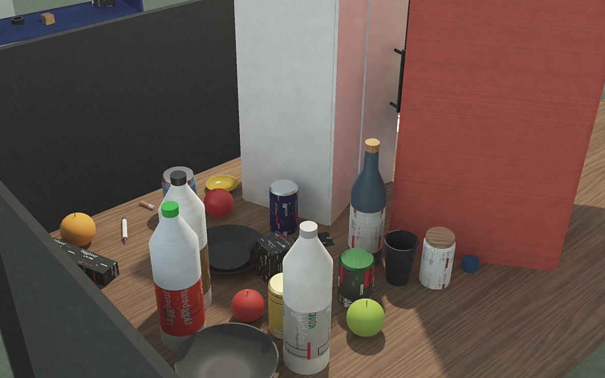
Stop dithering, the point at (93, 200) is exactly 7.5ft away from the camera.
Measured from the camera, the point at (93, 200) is 7.5ft away.
